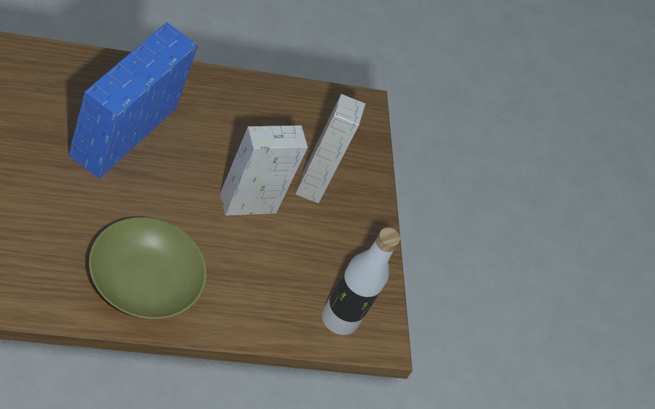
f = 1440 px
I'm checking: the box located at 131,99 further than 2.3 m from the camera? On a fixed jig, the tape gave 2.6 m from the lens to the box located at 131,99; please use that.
Yep
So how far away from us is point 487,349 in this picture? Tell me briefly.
3.9 m from the camera.
